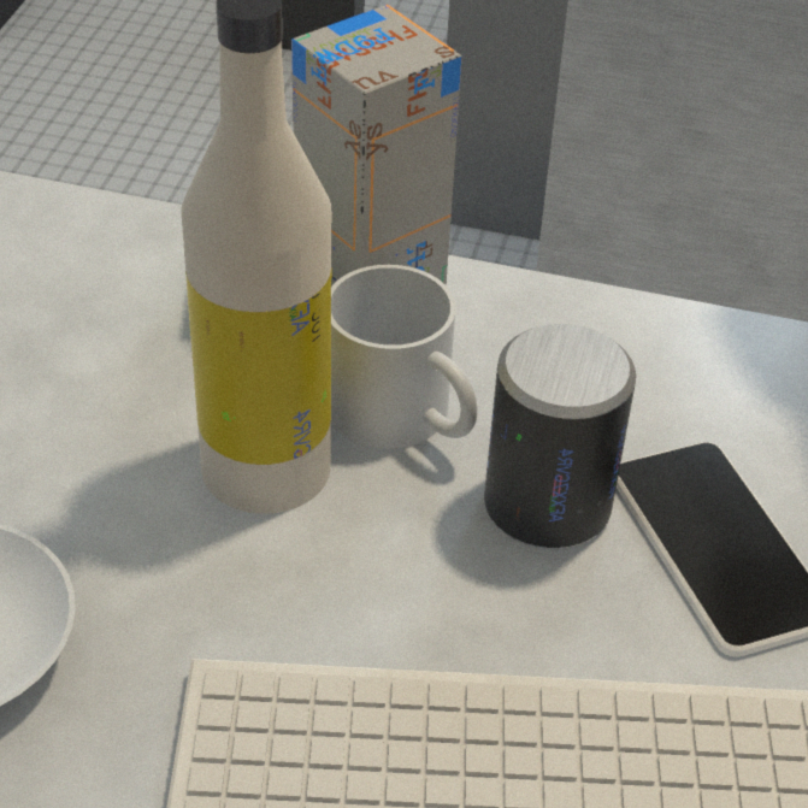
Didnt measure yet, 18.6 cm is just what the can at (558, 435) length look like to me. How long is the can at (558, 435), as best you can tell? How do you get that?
Depth ≈ 88.3 cm
Edge pixels: (537, 547), (574, 325)
Apparent size = √((574 − 537)² + (547 − 325)²) = 225 px
Focal length ≈ 1600 px
Real size = depth × apparent size ÷ focal length = 88.3 × 225 ÷ 1600 = 12.4 cm
